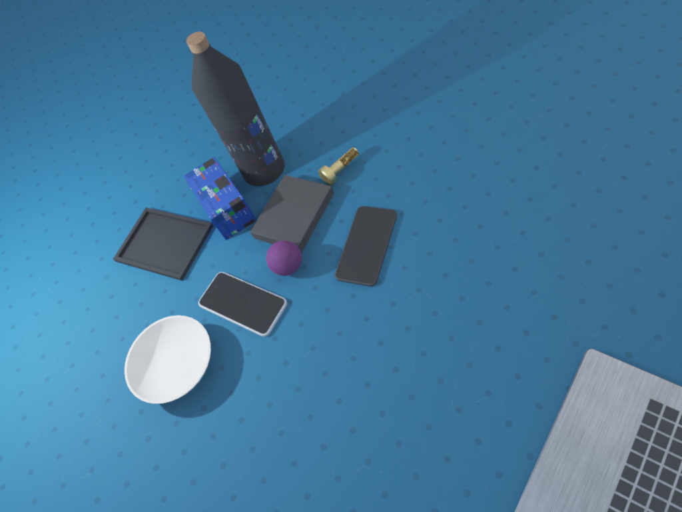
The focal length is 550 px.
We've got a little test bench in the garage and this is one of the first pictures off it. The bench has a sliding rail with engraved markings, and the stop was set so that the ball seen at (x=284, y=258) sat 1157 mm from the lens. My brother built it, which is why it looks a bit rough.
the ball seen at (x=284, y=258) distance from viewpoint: 1157 mm
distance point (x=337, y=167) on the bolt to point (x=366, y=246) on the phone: 225 mm
